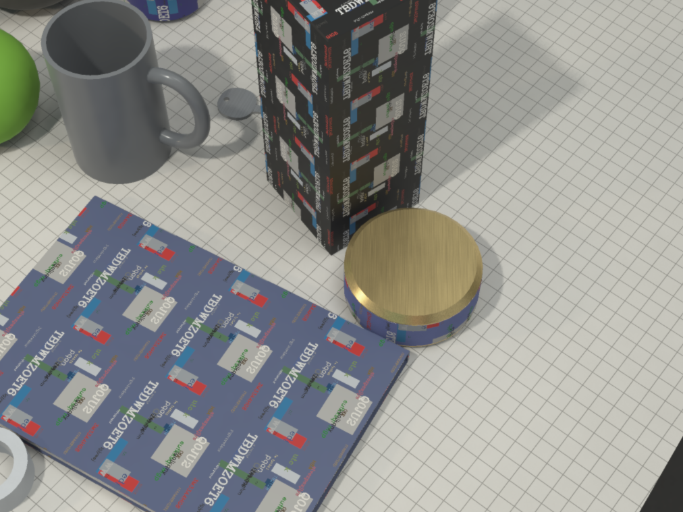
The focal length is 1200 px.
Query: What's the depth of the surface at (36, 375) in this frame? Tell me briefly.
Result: Around 71.2 centimeters.
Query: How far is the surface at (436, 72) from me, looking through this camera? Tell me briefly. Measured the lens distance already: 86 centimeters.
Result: That's 86 centimeters.
